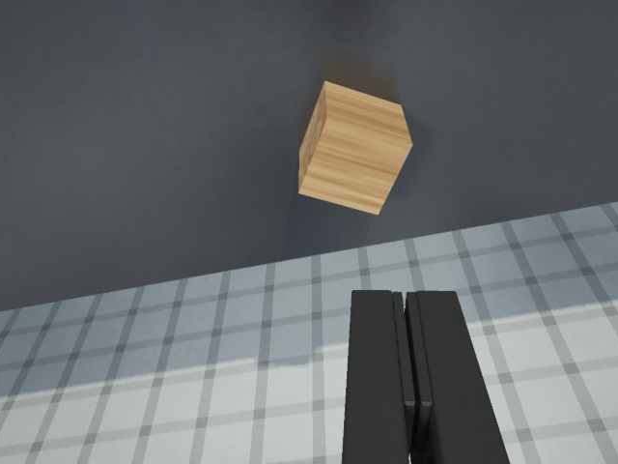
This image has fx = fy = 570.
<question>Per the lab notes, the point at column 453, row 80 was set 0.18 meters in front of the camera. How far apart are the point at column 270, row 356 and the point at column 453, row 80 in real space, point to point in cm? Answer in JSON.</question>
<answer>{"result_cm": 20.8}</answer>
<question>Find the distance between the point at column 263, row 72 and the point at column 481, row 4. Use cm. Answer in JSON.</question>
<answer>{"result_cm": 6.8}</answer>
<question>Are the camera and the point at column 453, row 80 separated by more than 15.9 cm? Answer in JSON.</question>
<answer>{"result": true}</answer>
